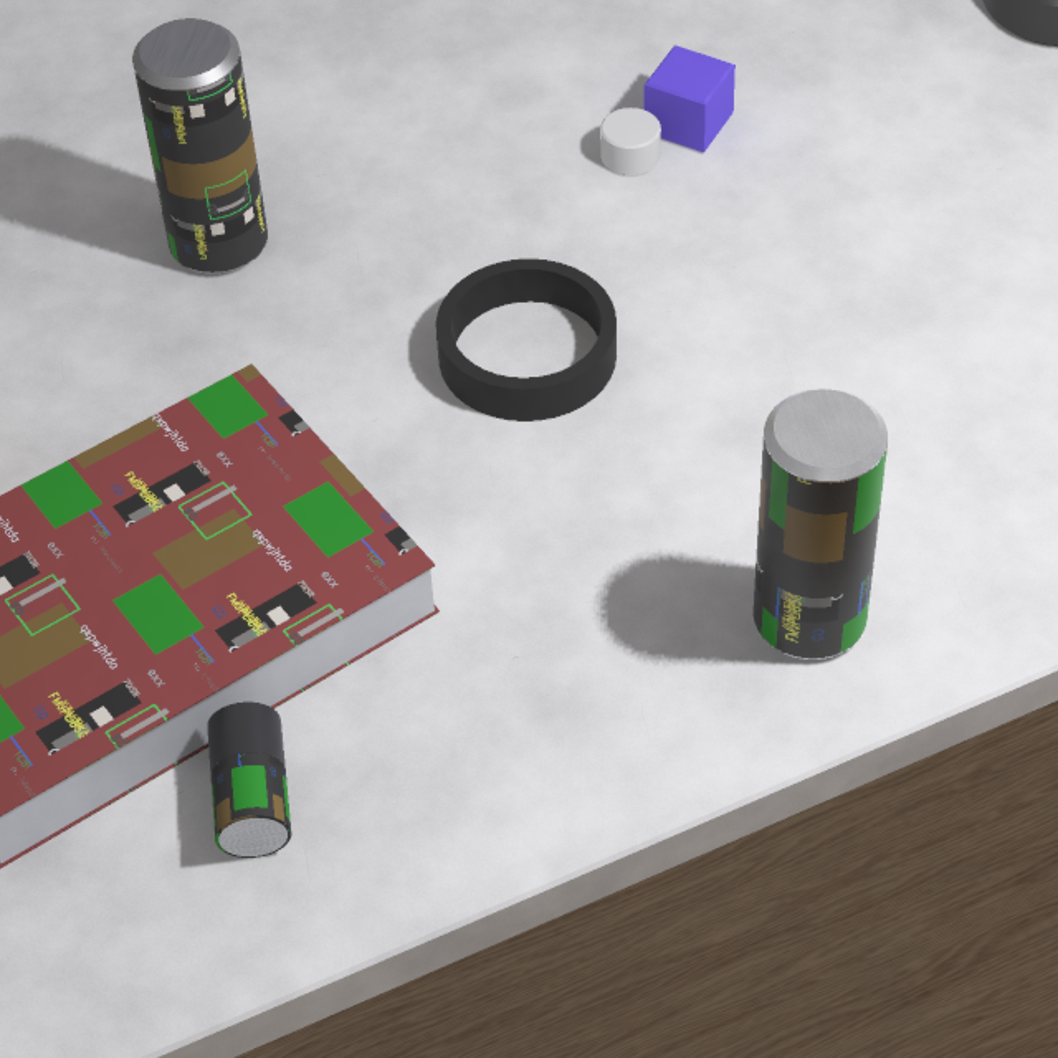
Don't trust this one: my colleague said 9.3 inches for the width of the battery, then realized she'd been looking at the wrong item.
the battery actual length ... 2.7 inches.
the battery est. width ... 1.2 inches.
